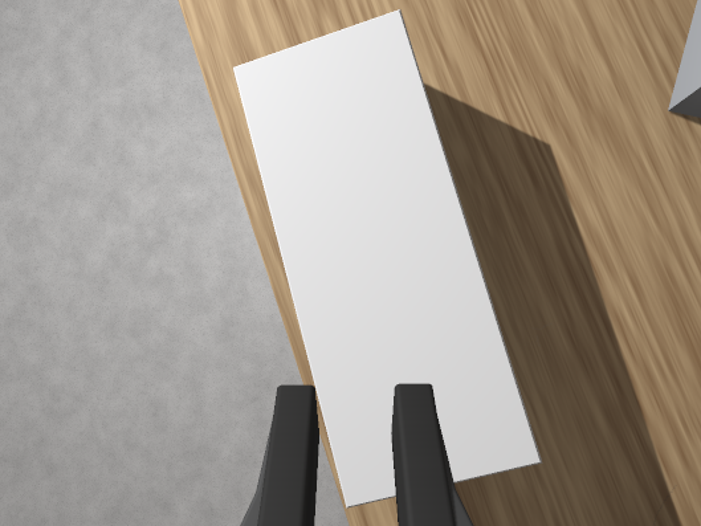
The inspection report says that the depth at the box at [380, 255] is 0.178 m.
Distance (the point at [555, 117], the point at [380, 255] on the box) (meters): 0.122
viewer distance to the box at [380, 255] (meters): 0.178
